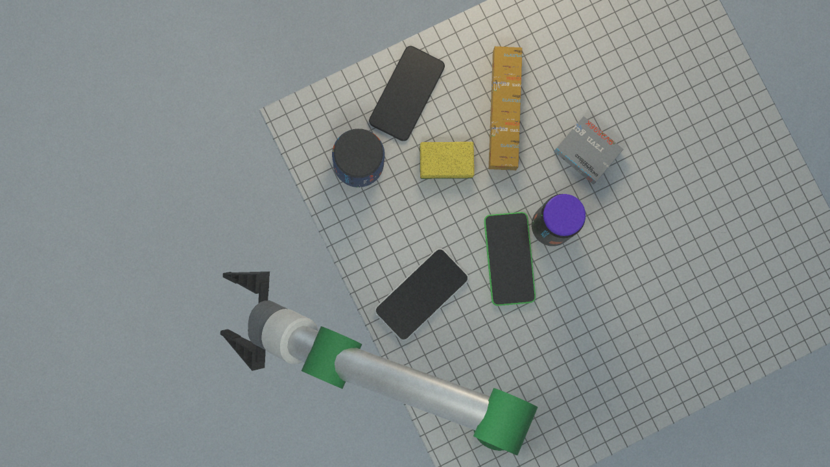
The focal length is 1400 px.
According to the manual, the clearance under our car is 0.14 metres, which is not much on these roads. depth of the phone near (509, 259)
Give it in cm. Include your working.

True size ≈ 7.2 cm
Opposite edges: (487, 261), (531, 256)
Size in the image = √((531 − 487)² + (261 − 256)²) = 44 px
Distance = focal length × true size / size in the image = 1400 × 7.2 / 44 = 229.1 cm
